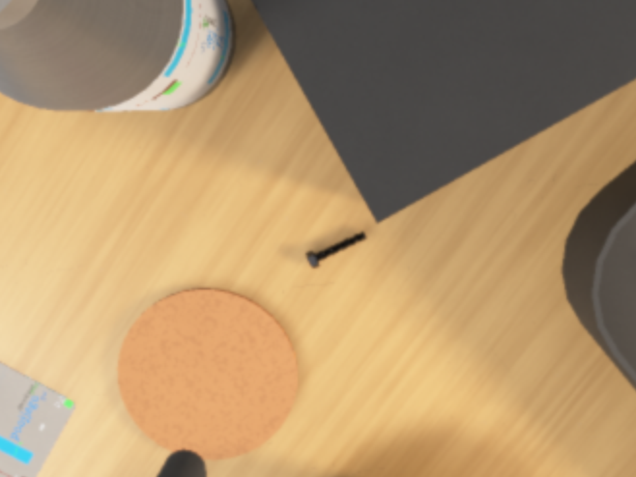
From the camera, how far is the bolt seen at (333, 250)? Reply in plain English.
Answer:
In camera coordinates, the bolt seen at (333, 250) has a depth of 389 mm.
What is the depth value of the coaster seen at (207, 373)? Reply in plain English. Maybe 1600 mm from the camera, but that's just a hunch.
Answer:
In camera coordinates, the coaster seen at (207, 373) has a depth of 404 mm.
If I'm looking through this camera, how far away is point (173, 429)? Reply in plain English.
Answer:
Along the camera's viewing axis, point (173, 429) is 410 mm out.
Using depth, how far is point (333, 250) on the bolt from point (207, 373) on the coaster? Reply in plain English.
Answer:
As the crow flies, point (333, 250) on the bolt to point (207, 373) on the coaster is 90 mm.
